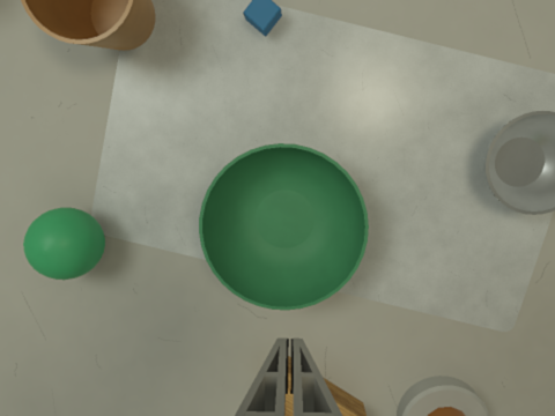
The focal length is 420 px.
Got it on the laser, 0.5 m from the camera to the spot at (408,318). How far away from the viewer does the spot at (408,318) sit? 0.5 m
